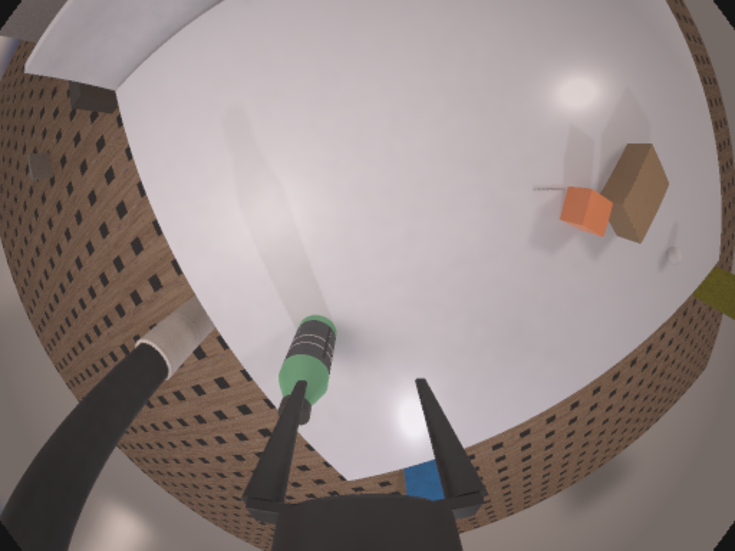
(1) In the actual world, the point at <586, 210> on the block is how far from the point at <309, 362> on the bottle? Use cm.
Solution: 37.6 centimeters
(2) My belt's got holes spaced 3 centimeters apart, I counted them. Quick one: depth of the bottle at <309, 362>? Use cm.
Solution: 26.2 centimeters
